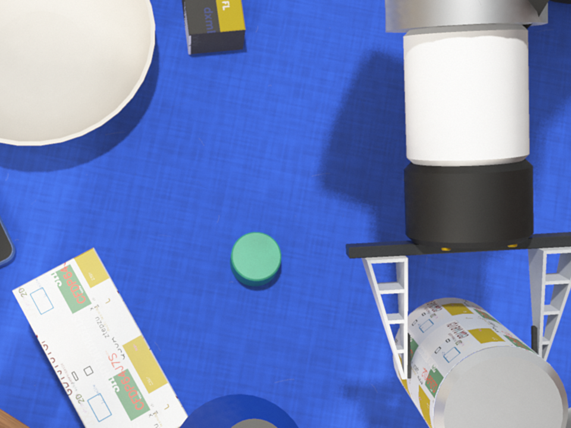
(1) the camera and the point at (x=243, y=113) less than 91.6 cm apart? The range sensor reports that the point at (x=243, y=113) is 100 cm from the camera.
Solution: no
